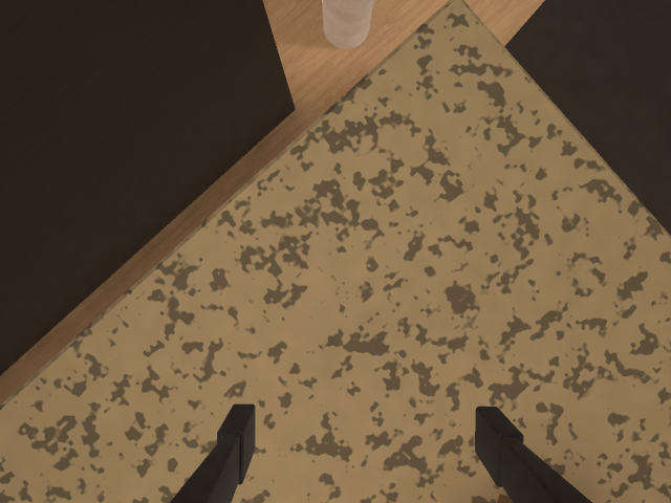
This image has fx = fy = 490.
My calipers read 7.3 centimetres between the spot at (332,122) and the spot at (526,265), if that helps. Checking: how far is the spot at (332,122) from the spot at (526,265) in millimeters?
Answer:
73
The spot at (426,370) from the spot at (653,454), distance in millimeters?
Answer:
74
